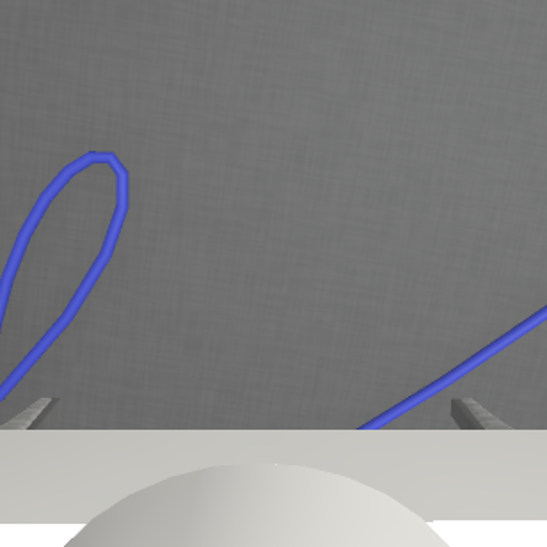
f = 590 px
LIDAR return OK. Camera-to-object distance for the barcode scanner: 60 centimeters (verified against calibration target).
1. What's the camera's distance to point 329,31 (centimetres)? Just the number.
24.3
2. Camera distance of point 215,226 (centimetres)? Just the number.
26.1
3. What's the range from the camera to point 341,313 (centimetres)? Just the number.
27
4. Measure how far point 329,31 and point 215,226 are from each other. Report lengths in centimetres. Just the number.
9.6
